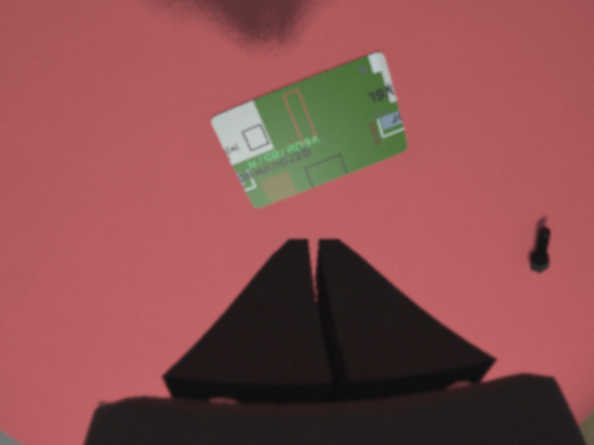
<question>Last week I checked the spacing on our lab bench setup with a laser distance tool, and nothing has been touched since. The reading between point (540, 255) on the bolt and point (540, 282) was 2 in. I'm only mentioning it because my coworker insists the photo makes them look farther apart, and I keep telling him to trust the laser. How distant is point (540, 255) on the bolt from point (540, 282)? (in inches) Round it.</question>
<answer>2</answer>
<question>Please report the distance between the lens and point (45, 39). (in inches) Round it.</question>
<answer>4</answer>
